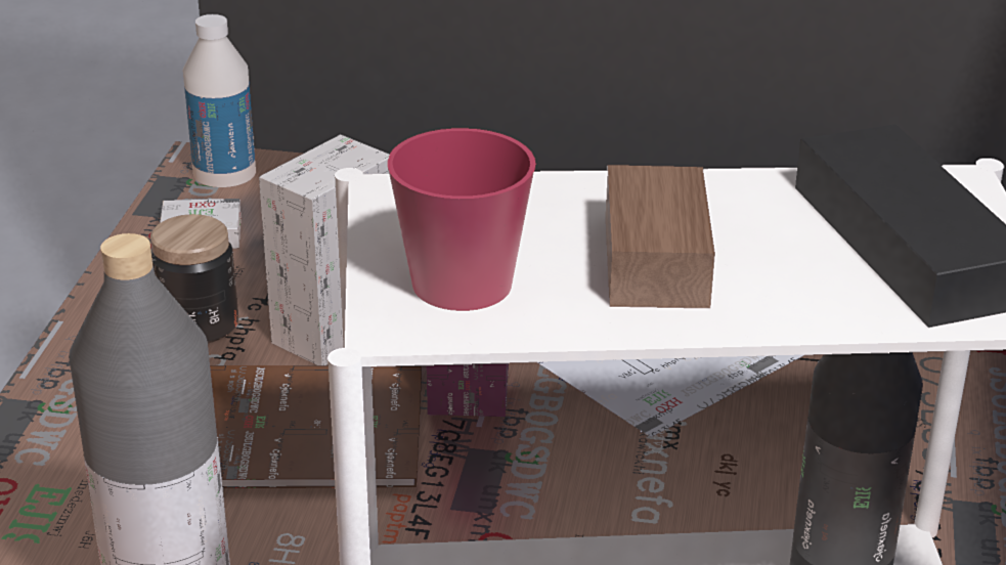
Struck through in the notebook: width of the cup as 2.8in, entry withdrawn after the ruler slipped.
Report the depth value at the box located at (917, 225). I'd say 43.6in.
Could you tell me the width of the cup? About 2.9in.
